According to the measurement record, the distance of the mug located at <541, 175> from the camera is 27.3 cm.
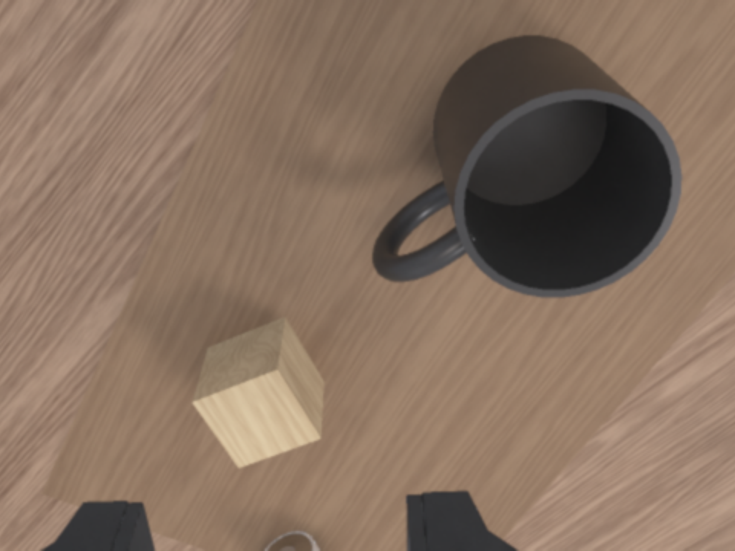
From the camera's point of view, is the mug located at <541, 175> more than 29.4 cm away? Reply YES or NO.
NO
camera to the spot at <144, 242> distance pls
28.9 cm
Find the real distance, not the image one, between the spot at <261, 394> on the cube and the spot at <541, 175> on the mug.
12.8 cm
